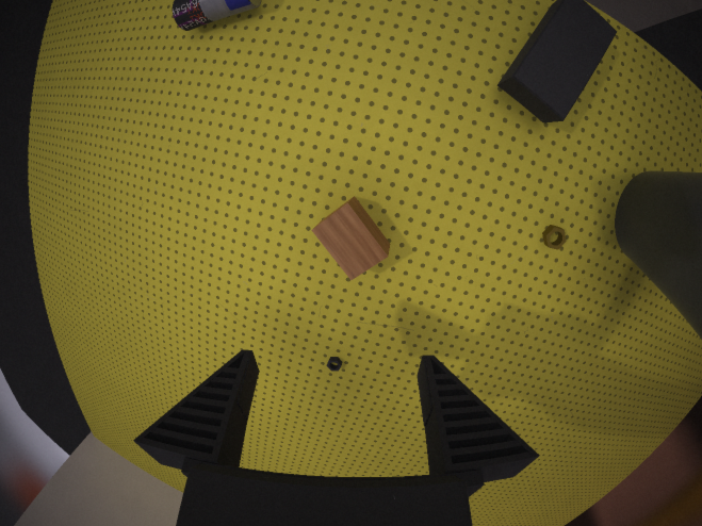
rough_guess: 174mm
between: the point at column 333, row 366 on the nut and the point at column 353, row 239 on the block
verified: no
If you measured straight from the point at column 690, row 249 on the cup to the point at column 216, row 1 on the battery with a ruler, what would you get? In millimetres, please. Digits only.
267

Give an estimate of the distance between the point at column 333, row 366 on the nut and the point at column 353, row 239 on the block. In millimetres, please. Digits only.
107

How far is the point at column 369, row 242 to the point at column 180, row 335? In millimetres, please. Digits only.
193

